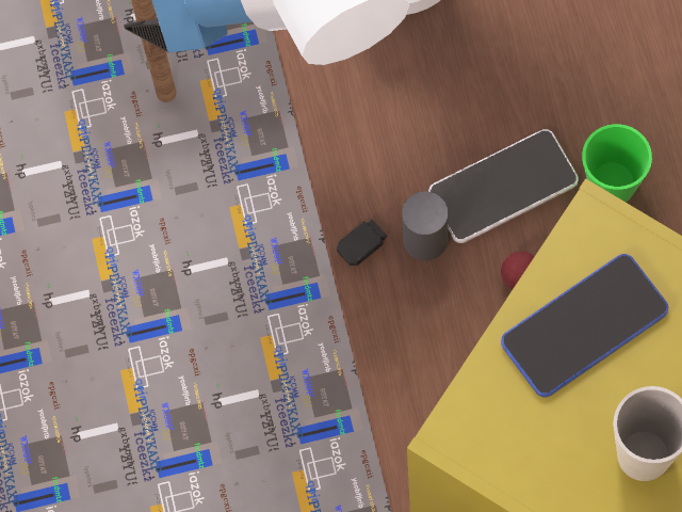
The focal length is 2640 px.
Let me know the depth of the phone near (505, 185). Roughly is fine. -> 2.6 meters or so.
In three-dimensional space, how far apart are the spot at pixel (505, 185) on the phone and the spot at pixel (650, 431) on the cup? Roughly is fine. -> Looks like 0.4 meters.
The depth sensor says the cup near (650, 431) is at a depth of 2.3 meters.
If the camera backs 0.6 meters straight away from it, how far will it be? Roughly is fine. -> That comes to 2.9 meters.
